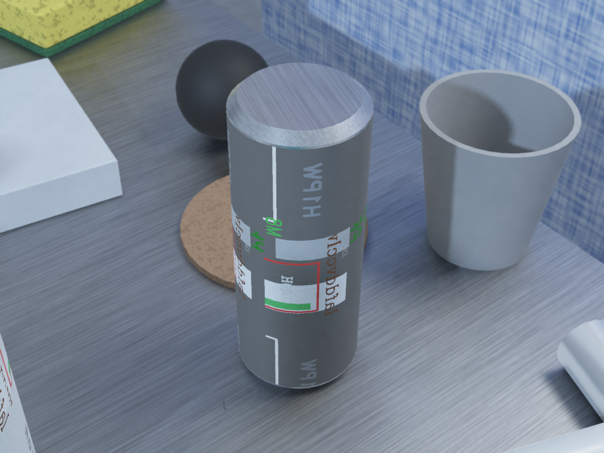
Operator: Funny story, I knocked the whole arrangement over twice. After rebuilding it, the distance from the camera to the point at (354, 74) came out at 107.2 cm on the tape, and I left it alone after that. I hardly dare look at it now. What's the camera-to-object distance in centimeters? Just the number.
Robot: 107.2
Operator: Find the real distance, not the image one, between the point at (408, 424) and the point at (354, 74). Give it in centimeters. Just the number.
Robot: 66.3
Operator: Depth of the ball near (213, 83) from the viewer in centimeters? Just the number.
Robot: 61.2
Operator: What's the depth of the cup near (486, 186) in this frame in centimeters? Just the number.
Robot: 50.6
